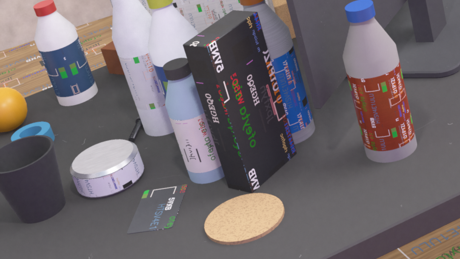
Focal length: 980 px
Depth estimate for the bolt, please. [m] Roughly 1.281 m from the viewpoint.
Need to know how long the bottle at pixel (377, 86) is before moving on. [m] Around 0.183 m long.
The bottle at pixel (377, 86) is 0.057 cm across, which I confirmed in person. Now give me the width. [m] That 0.057 cm doesn't fit this picture. I'd estimate 0.057 m.
